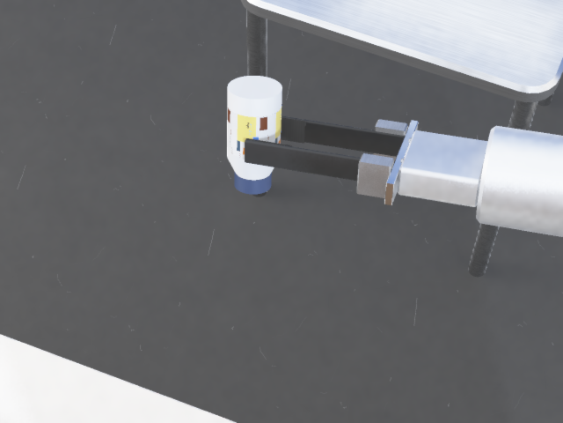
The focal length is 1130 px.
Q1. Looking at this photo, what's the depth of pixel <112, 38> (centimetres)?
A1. 206.2

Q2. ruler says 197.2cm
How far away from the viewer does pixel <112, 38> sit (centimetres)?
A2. 197.2

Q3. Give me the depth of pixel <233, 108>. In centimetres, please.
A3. 82.9

